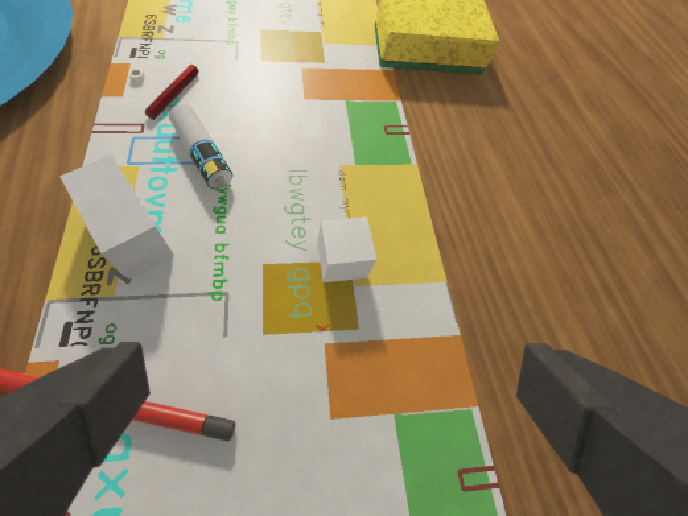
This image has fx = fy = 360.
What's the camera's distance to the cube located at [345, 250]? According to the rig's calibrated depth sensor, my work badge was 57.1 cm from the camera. The distance from the camera to the cube located at [345, 250] is 19.8 cm.
